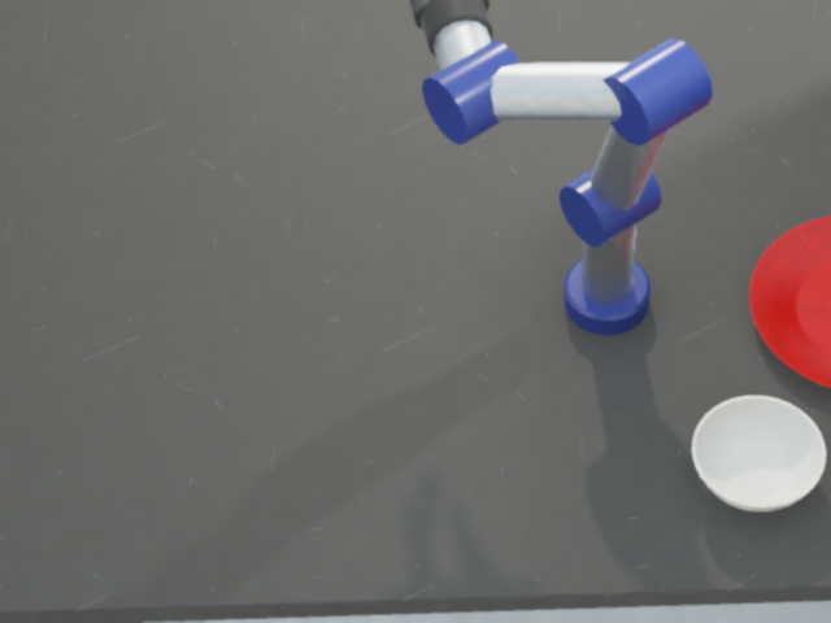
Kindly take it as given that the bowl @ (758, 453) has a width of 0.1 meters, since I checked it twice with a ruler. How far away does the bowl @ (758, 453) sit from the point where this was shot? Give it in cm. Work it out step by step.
Actual span = 10.0 cm, as given
Opposite edges: (694, 453), (825, 453)
Span in pixels = 825 - 694 = 131 px
Focal length ≈ 1850 px
Depth = focal length * actual span / span in pixels = 1850 * 10.0 / 131 = 141.2 cm
